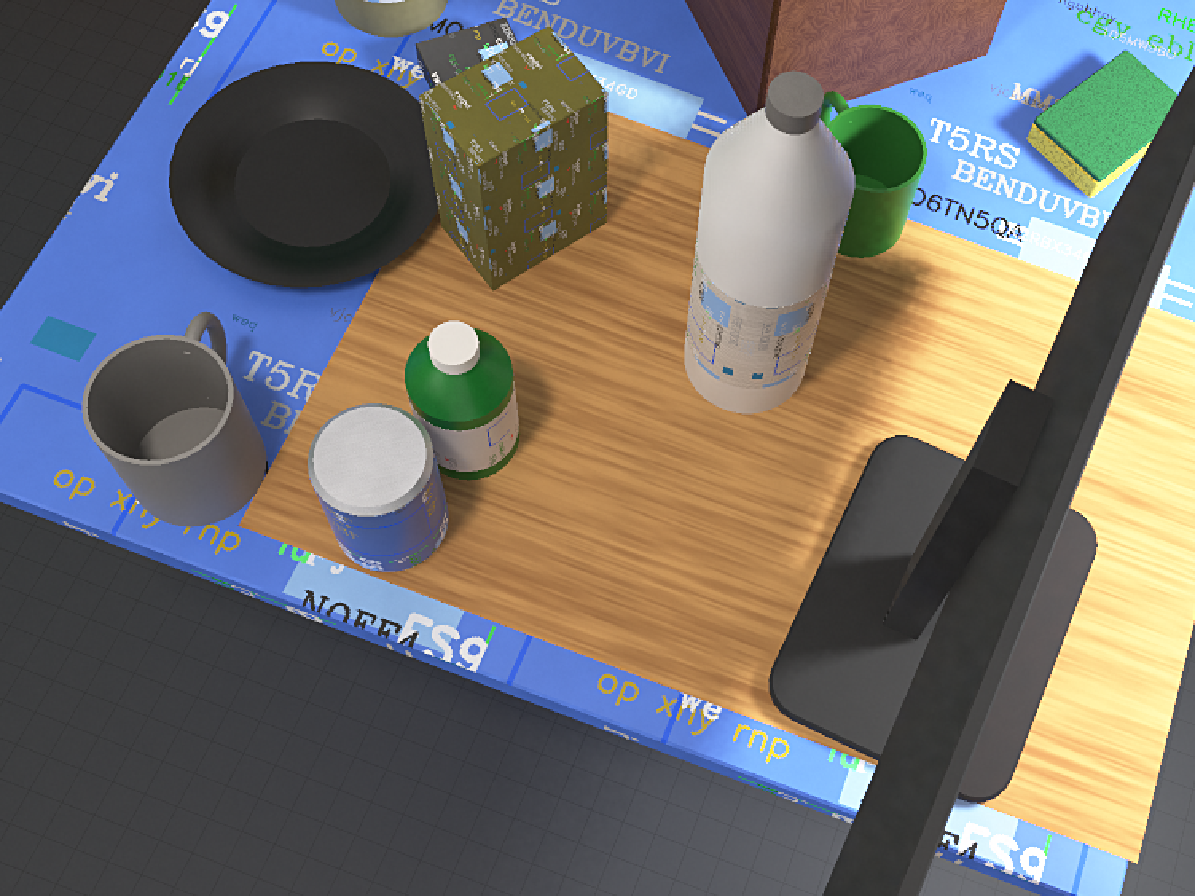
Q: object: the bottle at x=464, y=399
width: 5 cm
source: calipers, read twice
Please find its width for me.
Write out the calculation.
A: True span = 5.0 cm (from the question)
No estimate is needed, so the answer is 5.0 cm.
